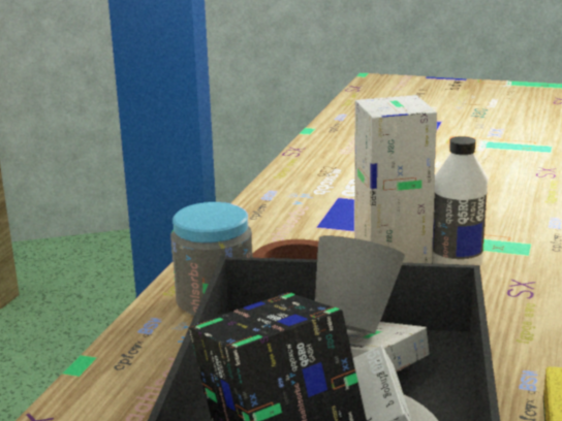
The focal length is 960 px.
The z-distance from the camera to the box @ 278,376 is 69.1 cm.
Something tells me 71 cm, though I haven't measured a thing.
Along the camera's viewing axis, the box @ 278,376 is 69.1 cm out.
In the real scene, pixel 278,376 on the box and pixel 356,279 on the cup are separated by 18.5 cm, point to point.
